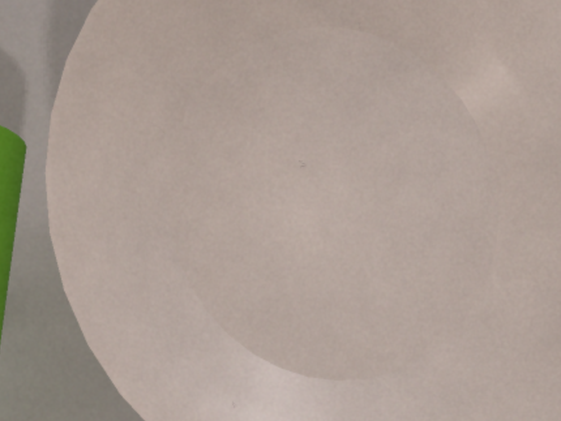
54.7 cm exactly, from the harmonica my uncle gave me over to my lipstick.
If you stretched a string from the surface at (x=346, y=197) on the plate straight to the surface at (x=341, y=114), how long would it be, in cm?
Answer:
Roughly 2.3 cm in a straight line.
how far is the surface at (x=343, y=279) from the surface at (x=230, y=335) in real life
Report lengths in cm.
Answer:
Roughly 3.6 cm.
